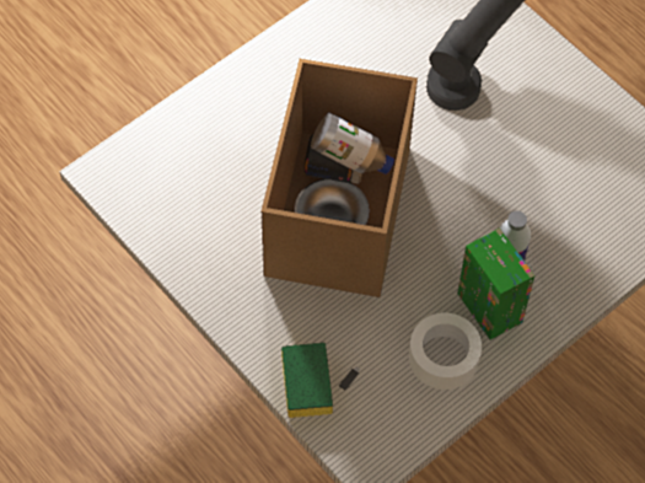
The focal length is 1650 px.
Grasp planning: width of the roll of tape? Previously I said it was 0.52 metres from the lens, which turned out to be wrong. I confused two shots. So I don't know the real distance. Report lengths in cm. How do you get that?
Distance from the camera ≈ 265.6 cm
Endpoints: (409, 351), (480, 351)
Apparent size = 480 − 409 = 71 px
True size = distance from the camera × apparent size / focal length = 265.6 × 71 / 1650 = 11.4 cm
